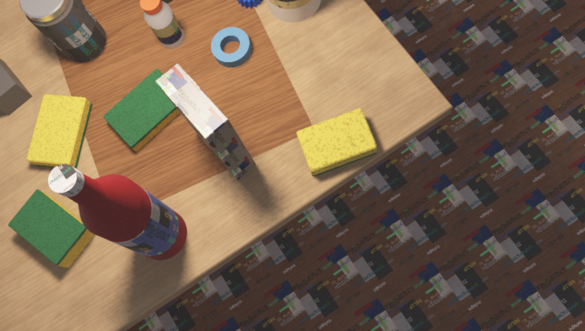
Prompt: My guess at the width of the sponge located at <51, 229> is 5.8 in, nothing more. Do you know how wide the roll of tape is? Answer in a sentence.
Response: I'd estimate 2.4 in.

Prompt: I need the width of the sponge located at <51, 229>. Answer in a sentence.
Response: I'd put it at 2.8 in.

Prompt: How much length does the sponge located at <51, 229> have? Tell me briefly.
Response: 4.3 in end to end.

